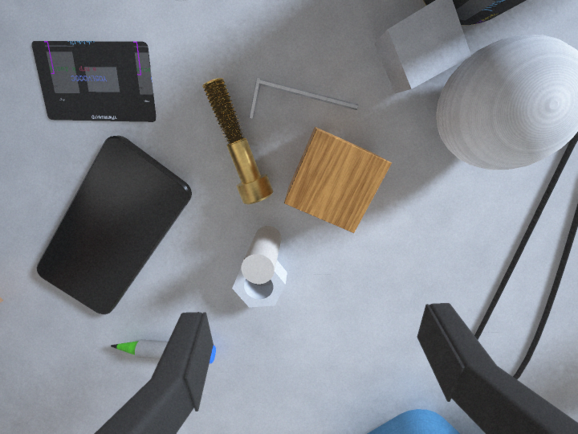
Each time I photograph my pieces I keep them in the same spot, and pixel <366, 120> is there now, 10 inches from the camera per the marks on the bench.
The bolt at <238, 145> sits 10 inches from the camera.
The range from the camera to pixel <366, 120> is 10 inches.
